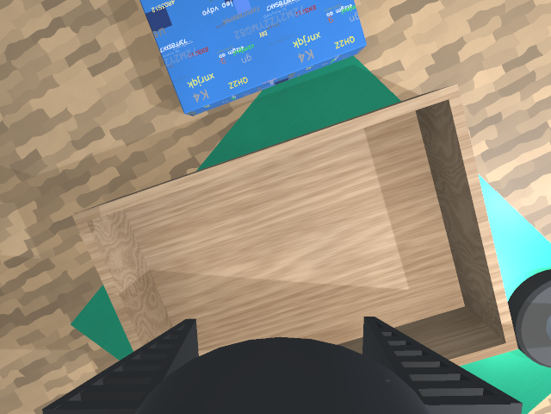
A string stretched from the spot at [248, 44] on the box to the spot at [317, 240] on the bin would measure 16.9 centimetres.
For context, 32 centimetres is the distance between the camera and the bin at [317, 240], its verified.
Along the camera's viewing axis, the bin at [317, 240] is 32 centimetres out.
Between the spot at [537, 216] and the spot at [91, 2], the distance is 41.7 centimetres.
